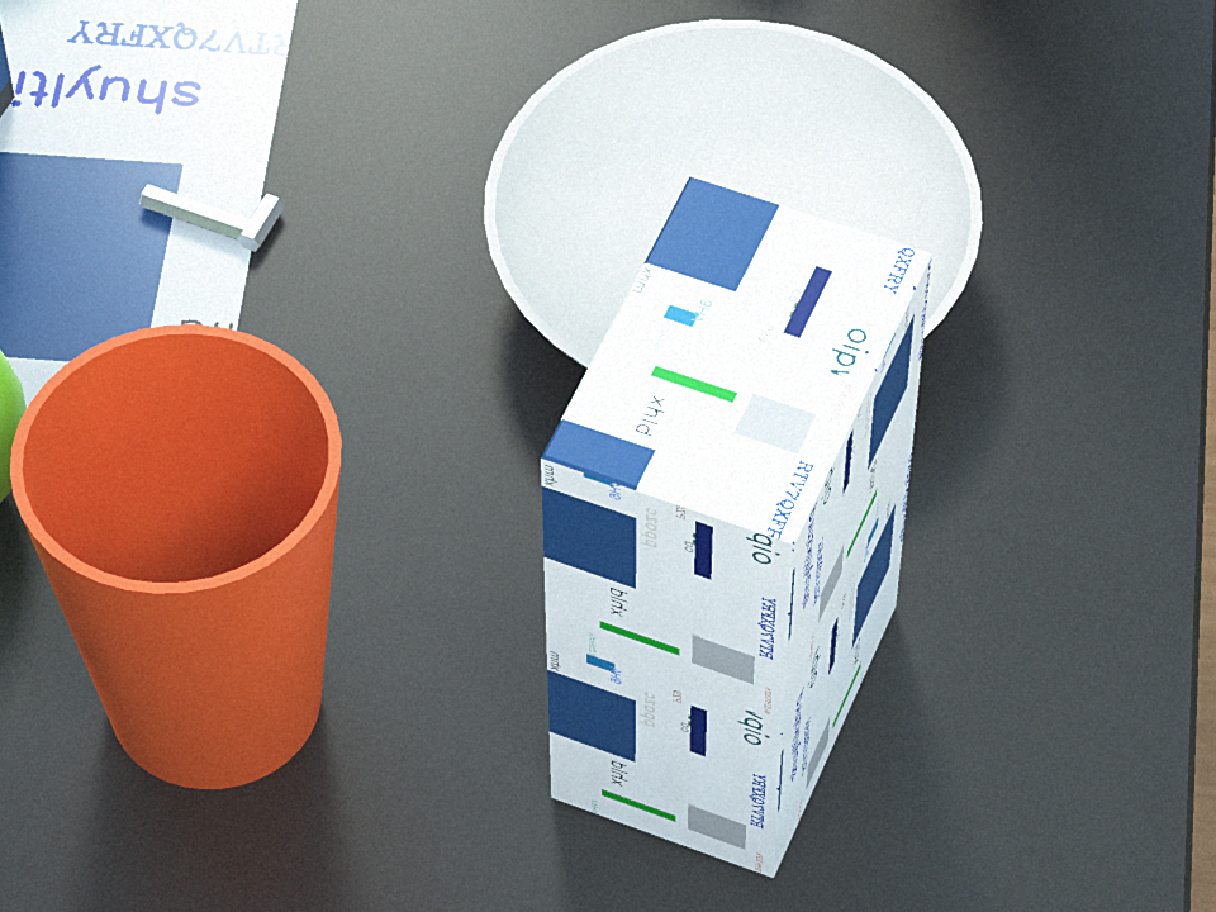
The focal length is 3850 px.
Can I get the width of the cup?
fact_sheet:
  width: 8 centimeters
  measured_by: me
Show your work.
Physical size ≈ 8.0 cm (given)
So the width is 8.0 cm.
